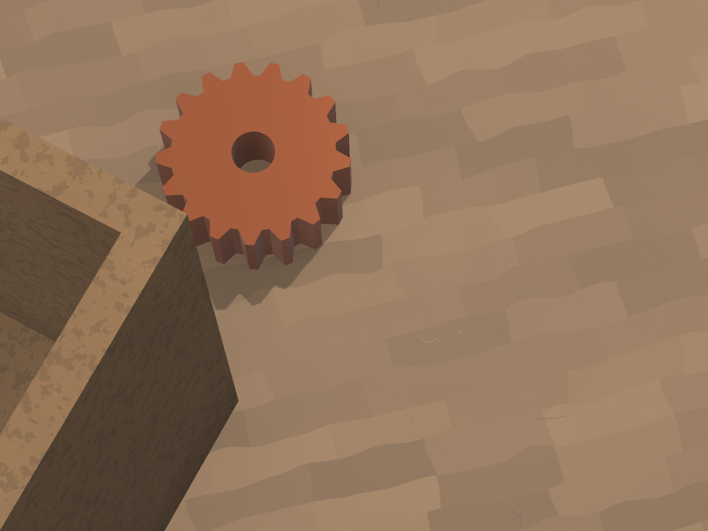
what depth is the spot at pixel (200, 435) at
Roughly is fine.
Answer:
Approximately 57 centimeters.
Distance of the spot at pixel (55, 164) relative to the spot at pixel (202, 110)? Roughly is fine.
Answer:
Approximately 16 centimeters.
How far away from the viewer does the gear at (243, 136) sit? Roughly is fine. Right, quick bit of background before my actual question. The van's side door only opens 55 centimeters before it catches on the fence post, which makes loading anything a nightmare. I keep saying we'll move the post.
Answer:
Approximately 60 centimeters.
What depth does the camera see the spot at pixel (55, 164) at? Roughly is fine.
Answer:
Approximately 44 centimeters.
